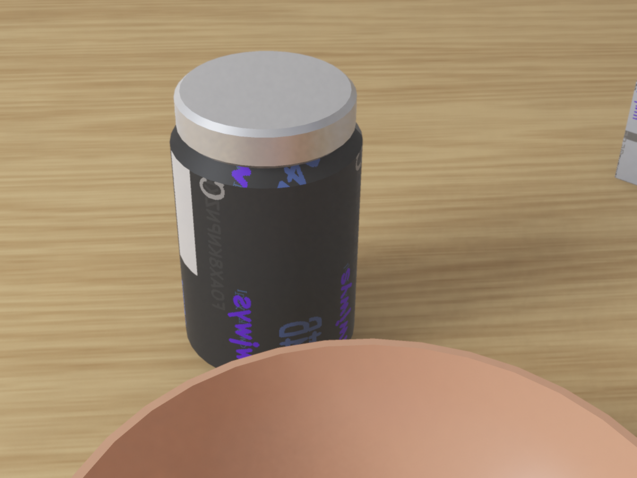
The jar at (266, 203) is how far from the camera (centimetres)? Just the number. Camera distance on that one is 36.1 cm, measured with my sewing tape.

36.1

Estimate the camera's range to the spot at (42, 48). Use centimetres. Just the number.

70

